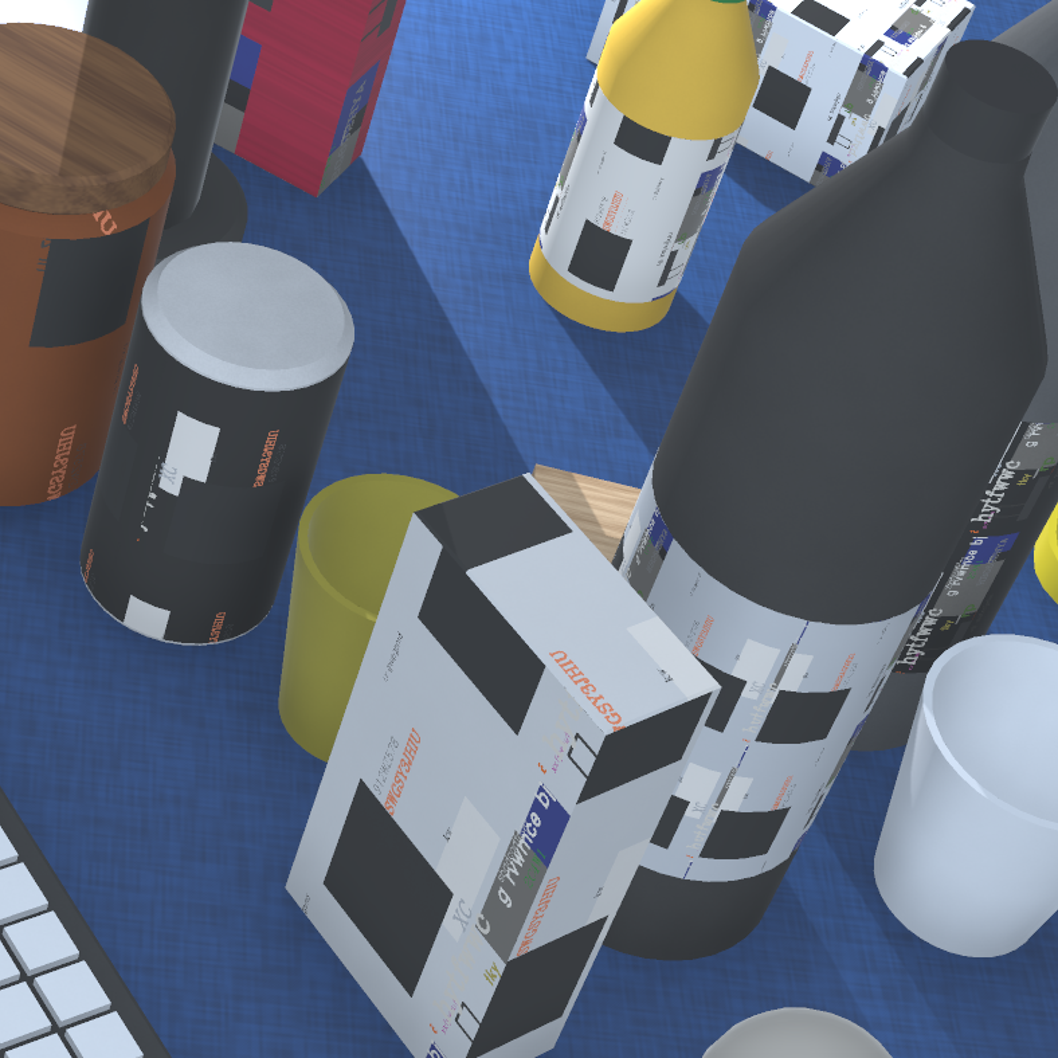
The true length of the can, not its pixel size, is 13.2 cm.
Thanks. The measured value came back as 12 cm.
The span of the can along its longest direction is 12 cm.
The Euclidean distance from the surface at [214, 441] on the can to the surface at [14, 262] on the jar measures 7.5 cm.
